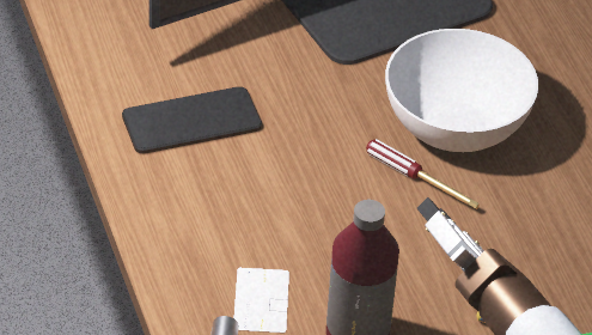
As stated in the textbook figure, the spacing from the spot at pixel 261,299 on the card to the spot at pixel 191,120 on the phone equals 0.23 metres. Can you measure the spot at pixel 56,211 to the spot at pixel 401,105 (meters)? 0.86
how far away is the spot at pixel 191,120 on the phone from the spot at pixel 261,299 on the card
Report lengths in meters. 0.23
